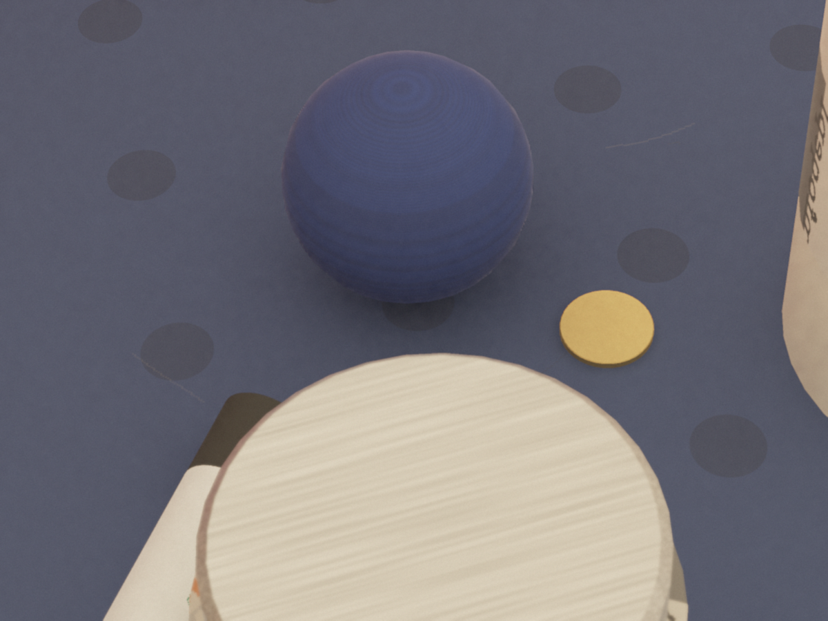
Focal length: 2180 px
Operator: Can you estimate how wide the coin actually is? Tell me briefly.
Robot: Looks like 21 mm.
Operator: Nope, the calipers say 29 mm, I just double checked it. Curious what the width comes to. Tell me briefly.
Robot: 29 mm
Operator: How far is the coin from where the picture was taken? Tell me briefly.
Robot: Depth: 677 mm.
